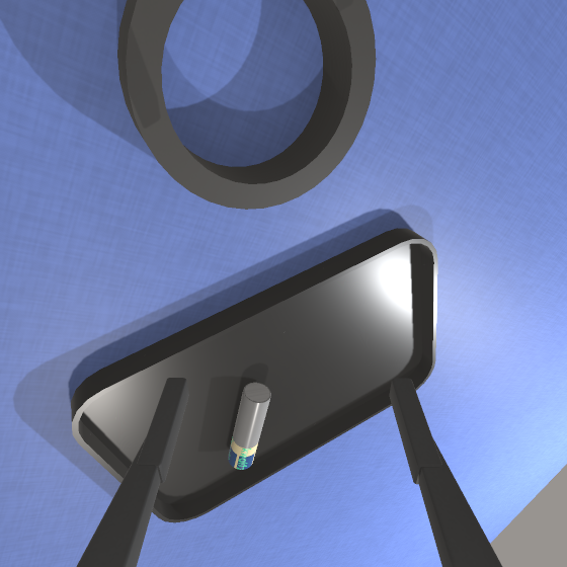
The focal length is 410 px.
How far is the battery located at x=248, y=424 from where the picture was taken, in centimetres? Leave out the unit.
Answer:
27
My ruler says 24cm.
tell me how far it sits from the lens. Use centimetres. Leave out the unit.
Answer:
24
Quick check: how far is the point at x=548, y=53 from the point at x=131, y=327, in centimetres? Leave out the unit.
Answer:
25
